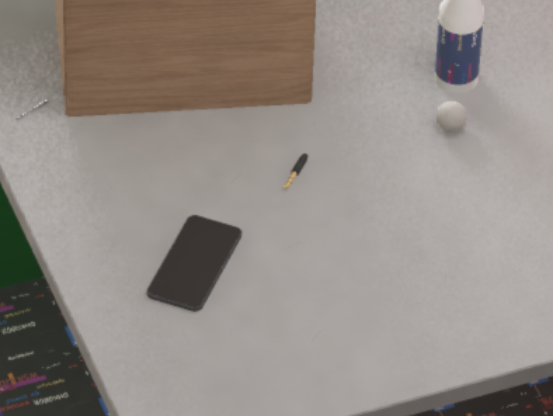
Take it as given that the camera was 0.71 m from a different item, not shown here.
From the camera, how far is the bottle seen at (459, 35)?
around 4.73 m
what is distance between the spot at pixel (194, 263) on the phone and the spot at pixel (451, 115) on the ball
around 0.41 m
